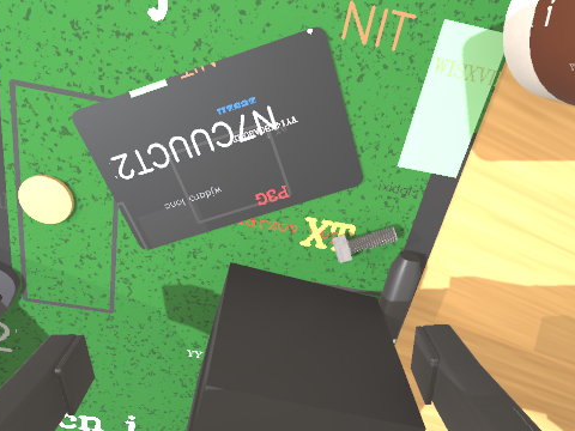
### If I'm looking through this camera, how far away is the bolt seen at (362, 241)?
150 mm

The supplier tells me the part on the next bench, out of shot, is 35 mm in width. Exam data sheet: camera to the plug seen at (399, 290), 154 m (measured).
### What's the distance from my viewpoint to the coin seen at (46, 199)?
145 mm

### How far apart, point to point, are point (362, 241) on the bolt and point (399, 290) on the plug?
24 mm

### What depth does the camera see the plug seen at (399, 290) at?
Roughly 154 mm. The 154 m figure must have the wrong number or unit.

